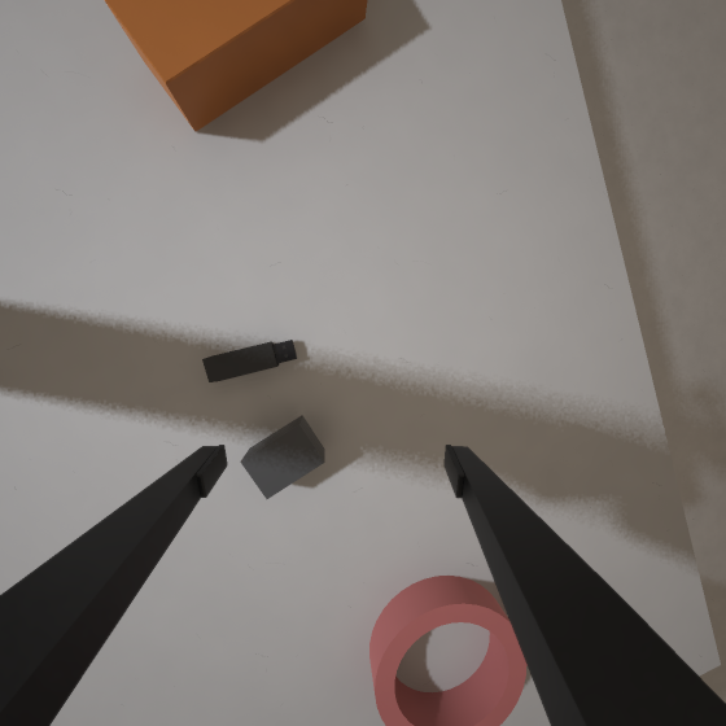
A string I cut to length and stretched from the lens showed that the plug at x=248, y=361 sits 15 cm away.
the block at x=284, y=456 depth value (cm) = 14
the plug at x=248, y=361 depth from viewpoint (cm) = 15
